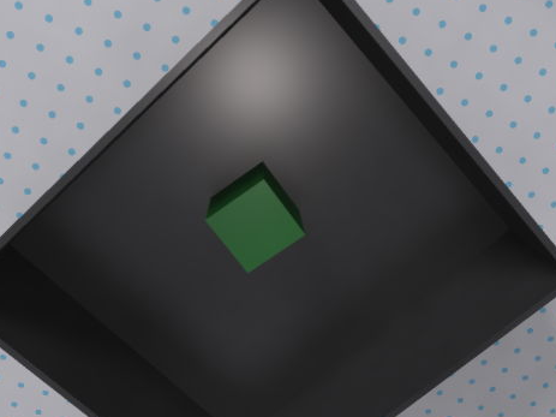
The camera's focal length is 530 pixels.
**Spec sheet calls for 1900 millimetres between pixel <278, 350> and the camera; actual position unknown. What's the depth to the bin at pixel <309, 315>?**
303 millimetres

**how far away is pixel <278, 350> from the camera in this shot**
310 millimetres

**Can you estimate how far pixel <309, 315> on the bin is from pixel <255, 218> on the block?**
85 millimetres

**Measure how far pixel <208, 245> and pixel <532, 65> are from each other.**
192 millimetres

